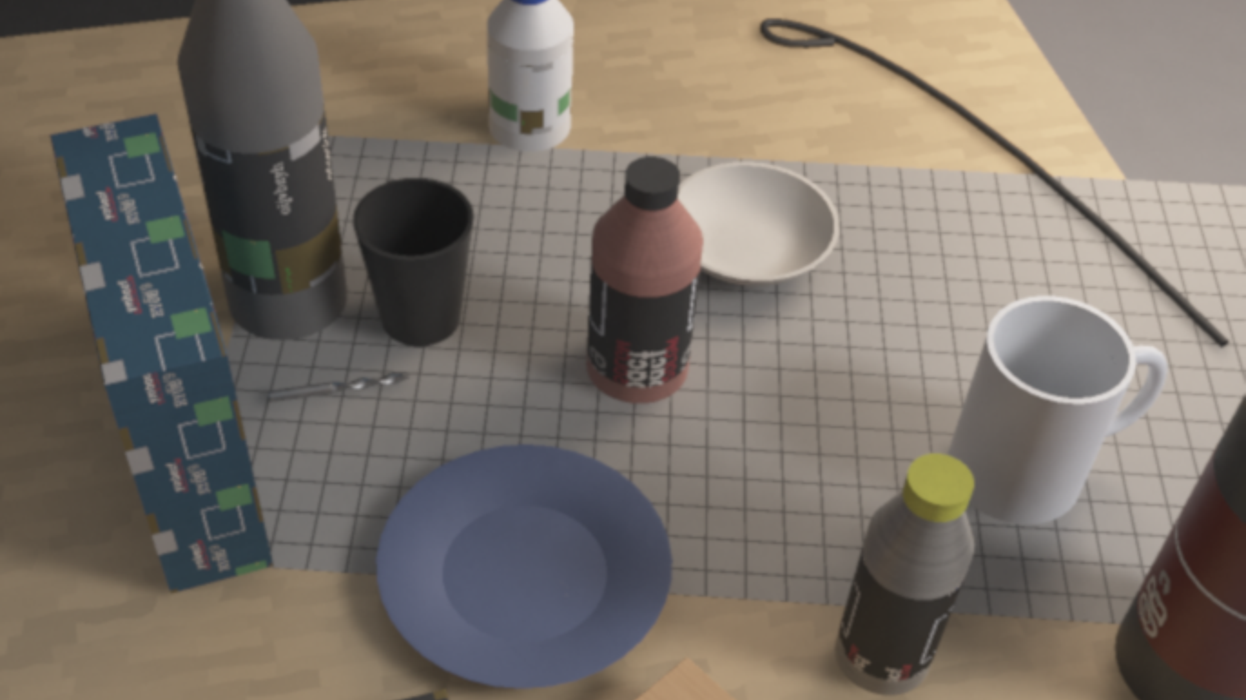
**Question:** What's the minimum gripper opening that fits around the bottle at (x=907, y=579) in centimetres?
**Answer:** 4.8 cm

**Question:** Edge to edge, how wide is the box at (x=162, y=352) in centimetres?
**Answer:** 5.6 cm

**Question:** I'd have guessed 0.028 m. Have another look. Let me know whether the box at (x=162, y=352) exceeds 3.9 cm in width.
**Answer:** yes

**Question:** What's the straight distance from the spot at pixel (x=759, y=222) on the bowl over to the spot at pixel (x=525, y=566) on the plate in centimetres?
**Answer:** 31.9 cm

